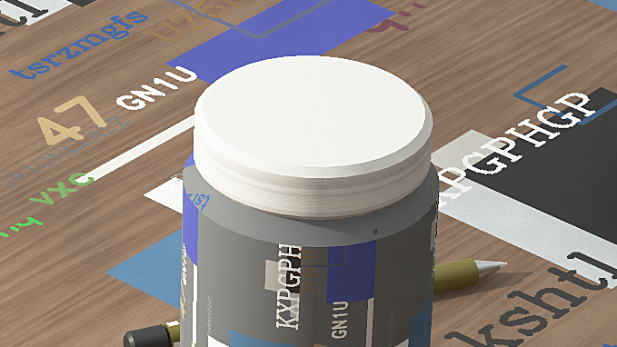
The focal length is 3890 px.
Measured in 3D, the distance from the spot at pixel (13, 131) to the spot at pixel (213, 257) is 271 millimeters.
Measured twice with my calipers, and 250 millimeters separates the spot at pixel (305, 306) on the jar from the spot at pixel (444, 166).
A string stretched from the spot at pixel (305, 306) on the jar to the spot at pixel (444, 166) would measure 250 millimeters.
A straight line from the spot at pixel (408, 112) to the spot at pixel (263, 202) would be 44 millimeters long.
